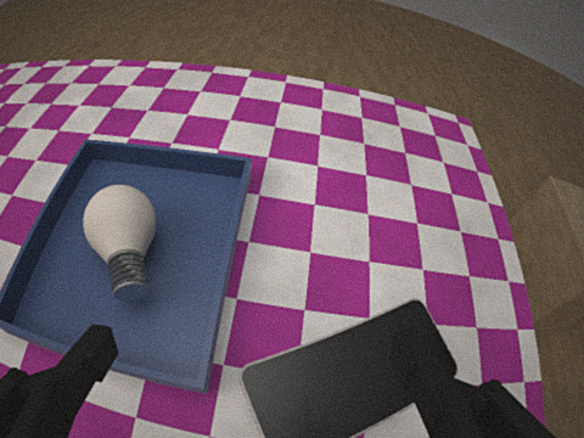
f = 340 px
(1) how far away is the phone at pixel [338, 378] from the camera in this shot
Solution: I'd estimate 20.7 centimetres.
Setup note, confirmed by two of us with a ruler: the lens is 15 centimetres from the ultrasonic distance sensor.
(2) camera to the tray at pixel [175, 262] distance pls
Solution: 24.6 centimetres or so.
